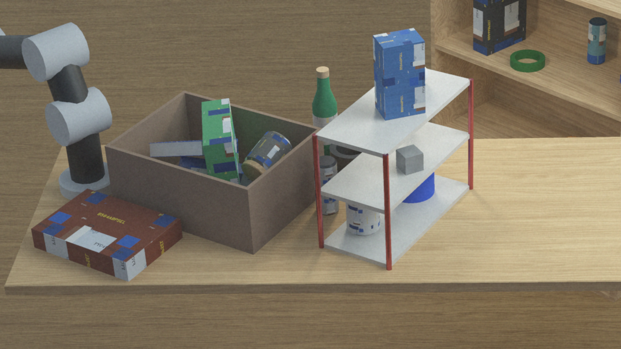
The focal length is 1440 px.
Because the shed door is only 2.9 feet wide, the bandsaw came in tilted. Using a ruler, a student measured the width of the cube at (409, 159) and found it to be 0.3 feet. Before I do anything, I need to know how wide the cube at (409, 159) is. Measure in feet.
0.3
